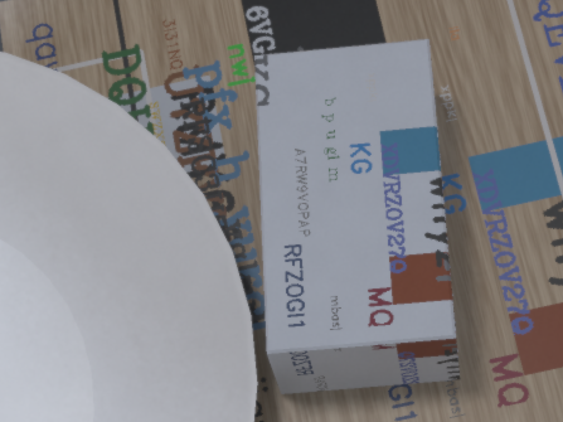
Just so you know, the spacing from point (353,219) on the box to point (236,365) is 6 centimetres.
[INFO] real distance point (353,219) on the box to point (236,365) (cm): 6
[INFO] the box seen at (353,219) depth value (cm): 60
